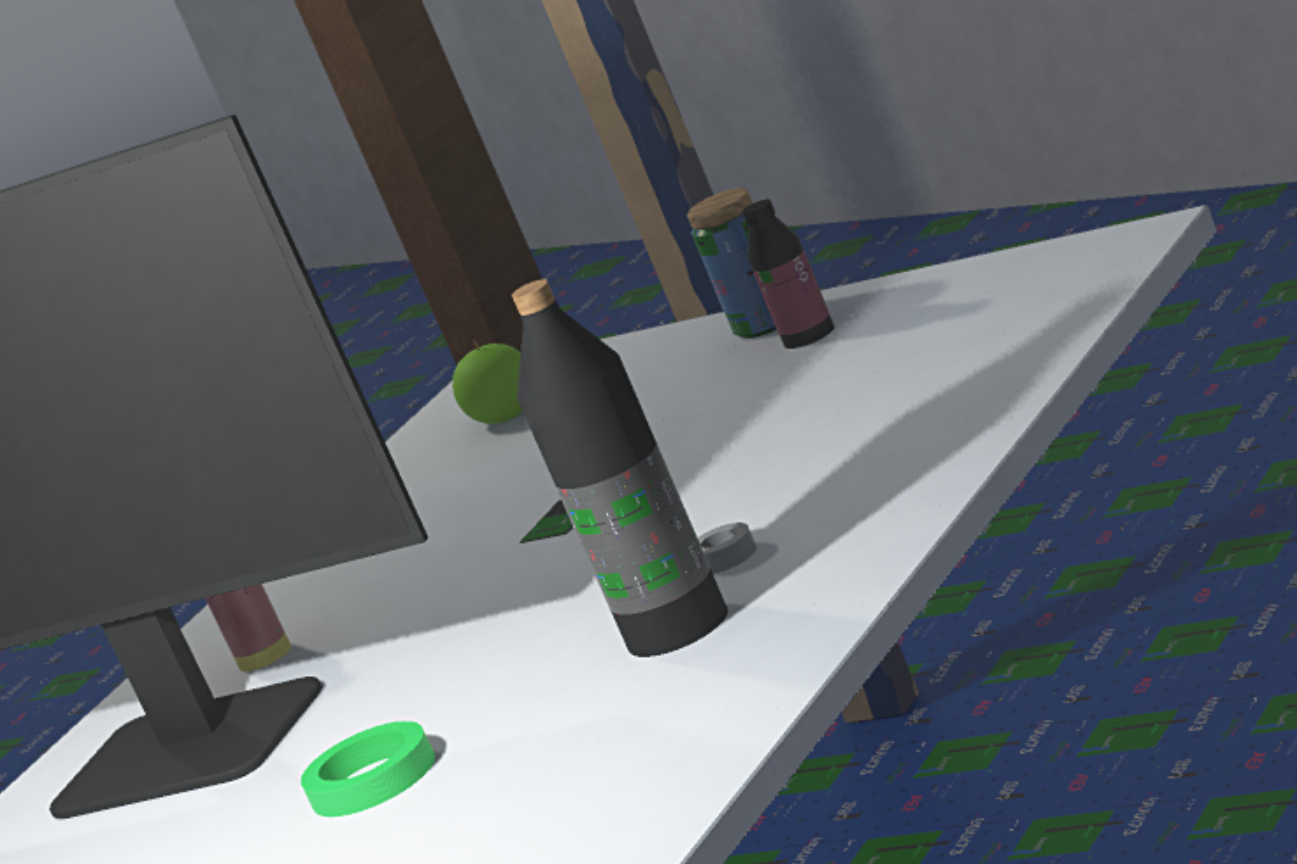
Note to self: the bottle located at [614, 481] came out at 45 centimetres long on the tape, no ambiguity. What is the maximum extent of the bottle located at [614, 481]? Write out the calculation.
True size ≈ 45.0 cm (from the question)
So the length is 45.0 cm.
